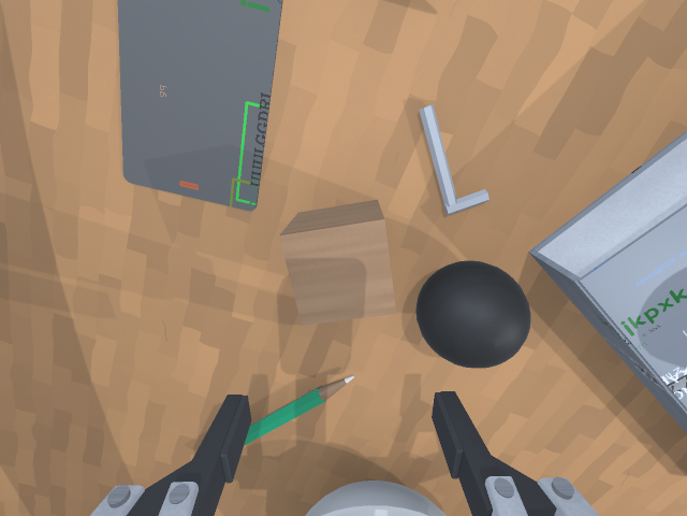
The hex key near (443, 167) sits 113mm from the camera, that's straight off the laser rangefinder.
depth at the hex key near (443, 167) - 113mm.
